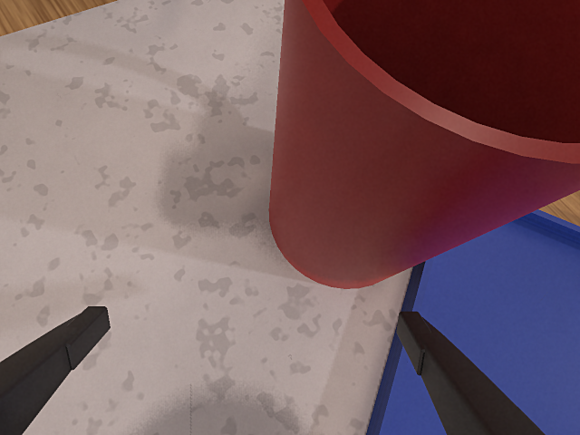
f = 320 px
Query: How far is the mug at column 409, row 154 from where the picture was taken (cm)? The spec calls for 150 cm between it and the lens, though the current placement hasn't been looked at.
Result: 4.8
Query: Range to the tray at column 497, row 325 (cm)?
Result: 14.6
